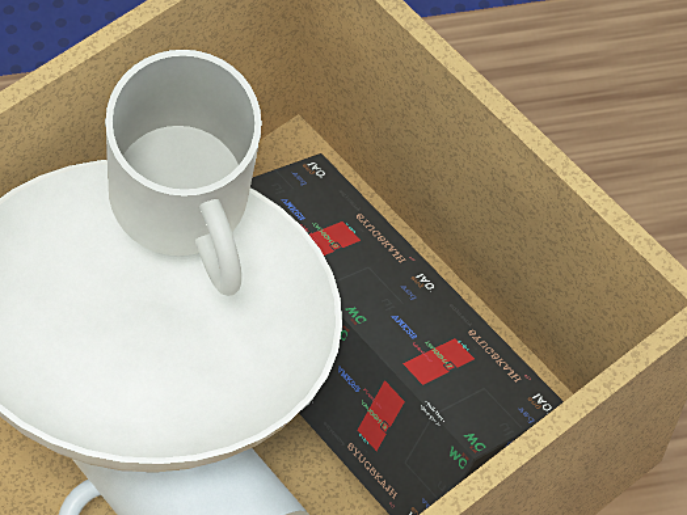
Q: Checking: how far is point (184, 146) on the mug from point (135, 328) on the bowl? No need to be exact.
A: 9 centimeters
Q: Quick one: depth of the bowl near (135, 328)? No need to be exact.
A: 92 centimeters
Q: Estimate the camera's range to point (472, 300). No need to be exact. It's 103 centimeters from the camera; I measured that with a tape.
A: 103 centimeters
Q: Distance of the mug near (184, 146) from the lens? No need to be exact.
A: 93 centimeters
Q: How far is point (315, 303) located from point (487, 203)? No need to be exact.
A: 11 centimeters
